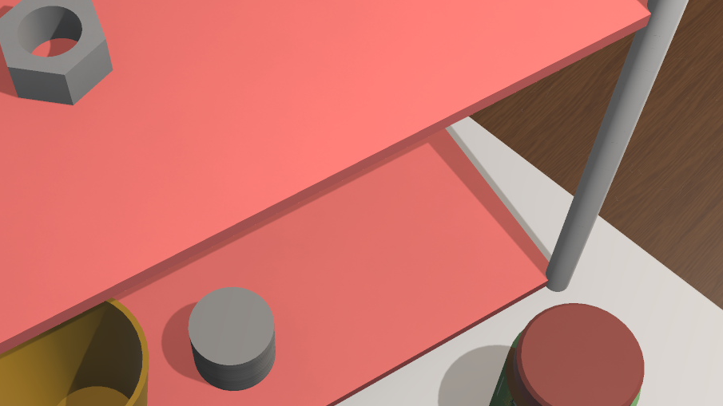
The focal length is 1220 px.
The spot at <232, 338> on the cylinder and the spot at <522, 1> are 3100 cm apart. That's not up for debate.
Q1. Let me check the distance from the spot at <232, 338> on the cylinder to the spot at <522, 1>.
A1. I think there's been a mix-up: it looks like 25.3 cm, not 3100 cm.

